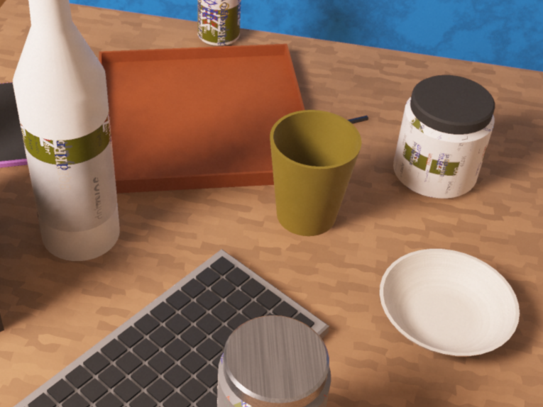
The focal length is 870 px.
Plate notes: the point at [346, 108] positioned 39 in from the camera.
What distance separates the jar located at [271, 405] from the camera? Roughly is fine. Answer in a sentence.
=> The camera is 22 in from the jar located at [271, 405].
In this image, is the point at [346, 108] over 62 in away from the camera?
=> no
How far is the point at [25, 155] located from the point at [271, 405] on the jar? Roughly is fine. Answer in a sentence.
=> It comes to 18 in.
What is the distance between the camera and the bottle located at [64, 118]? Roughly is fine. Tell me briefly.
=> 27 in.
